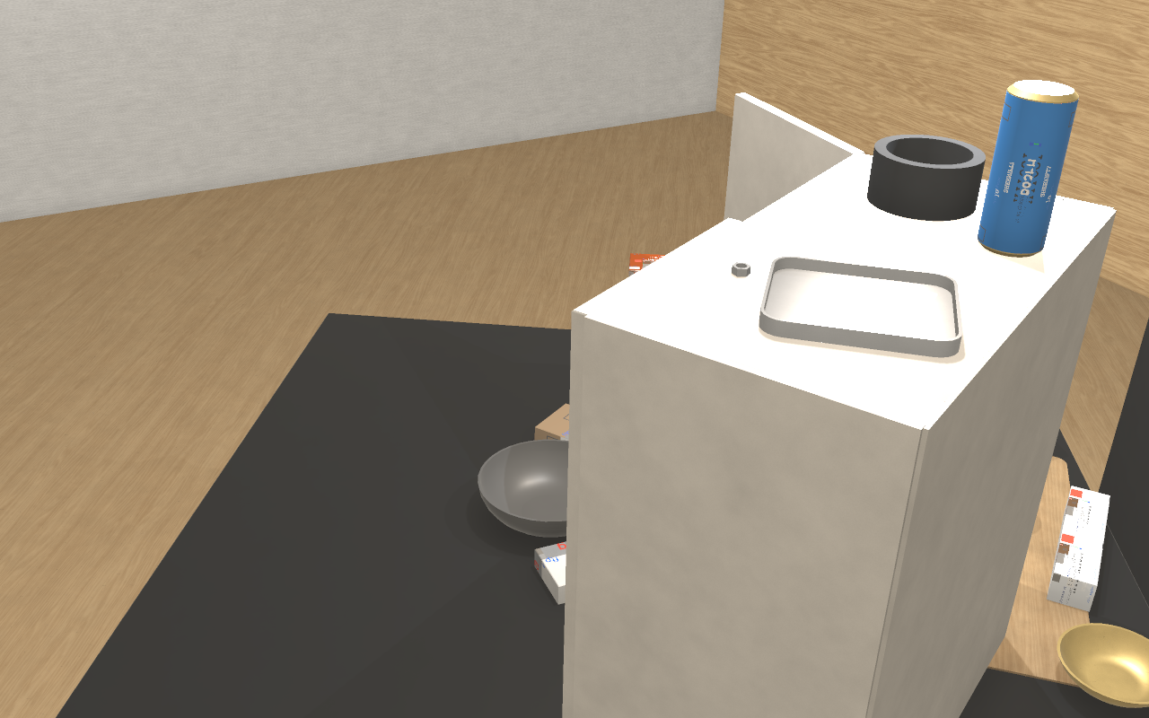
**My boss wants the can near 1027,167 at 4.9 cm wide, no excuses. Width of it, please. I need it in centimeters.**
5.1

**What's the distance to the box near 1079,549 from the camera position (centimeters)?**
135.8

